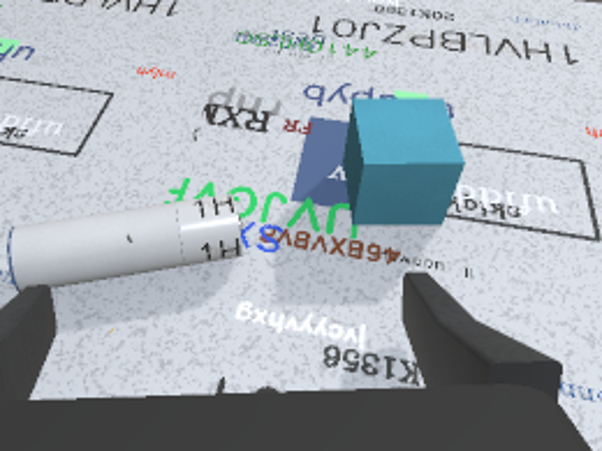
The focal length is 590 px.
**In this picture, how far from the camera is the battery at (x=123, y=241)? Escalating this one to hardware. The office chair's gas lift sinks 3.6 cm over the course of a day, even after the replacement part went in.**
17.8 cm

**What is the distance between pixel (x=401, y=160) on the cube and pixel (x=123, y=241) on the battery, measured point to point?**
8.9 cm

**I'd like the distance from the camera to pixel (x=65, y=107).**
24.1 cm

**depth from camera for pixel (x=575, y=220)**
21.9 cm

